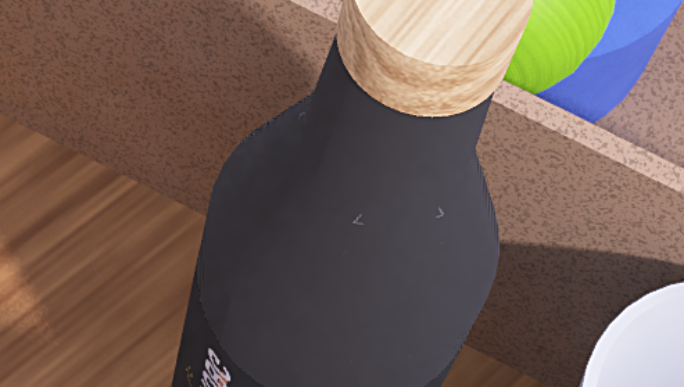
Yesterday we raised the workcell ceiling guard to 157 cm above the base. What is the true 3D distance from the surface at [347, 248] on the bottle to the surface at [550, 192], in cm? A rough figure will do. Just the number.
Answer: 11
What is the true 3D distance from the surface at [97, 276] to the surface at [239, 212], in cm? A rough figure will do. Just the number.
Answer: 16
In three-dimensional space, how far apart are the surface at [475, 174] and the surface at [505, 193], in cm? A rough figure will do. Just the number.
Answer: 10
